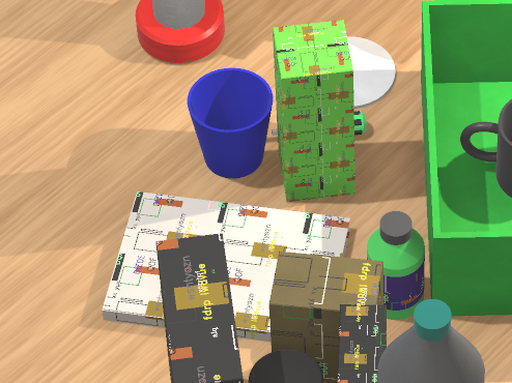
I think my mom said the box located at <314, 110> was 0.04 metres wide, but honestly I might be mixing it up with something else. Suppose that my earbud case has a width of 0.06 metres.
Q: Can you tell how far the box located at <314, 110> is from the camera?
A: 2.4 metres.
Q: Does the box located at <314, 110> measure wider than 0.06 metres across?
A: Yes.
